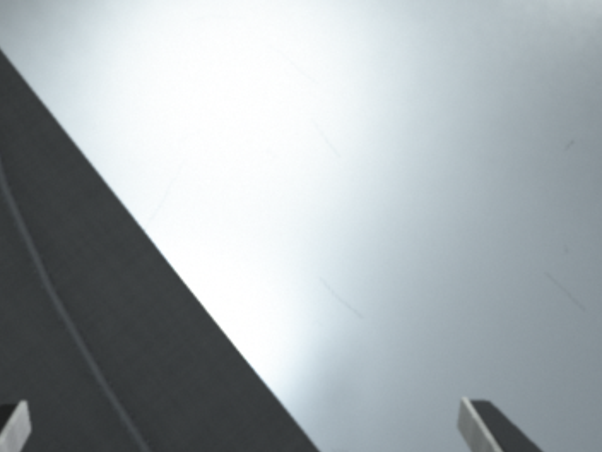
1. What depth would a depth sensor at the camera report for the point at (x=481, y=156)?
20.5 cm
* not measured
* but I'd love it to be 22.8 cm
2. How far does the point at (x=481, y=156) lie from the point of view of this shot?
20.5 cm
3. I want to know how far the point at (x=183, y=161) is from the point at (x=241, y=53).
4.6 cm
